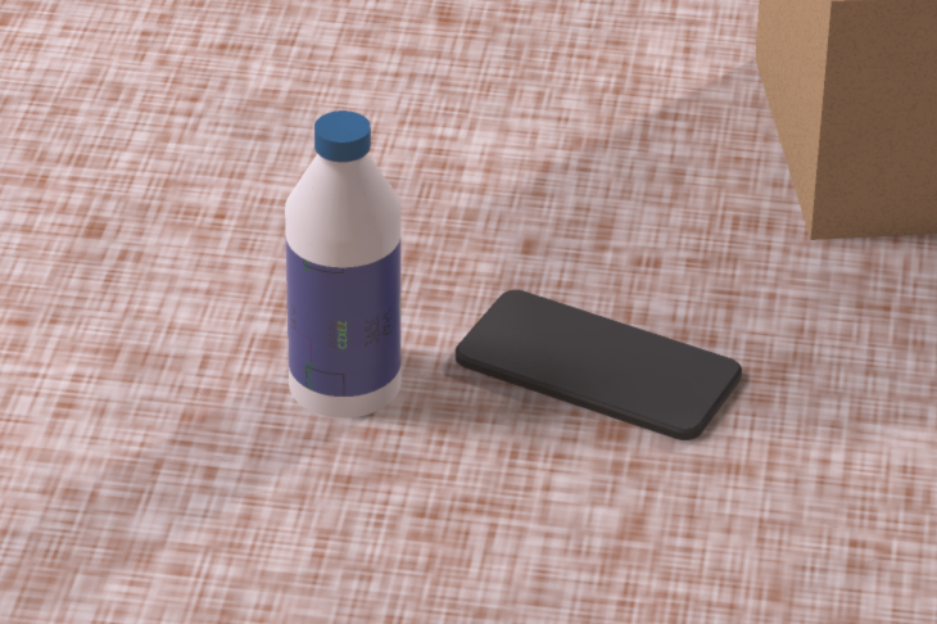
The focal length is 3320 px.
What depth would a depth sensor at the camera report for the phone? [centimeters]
188

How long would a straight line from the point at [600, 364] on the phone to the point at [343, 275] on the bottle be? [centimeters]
17

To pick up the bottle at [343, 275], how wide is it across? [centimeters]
6

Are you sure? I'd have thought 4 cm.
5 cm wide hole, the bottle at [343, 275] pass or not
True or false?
False

